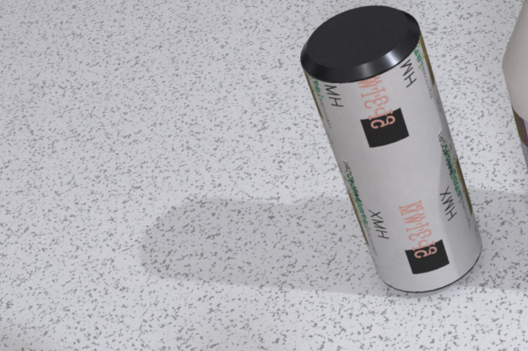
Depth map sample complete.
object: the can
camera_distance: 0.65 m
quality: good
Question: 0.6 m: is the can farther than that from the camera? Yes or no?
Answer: Yes.

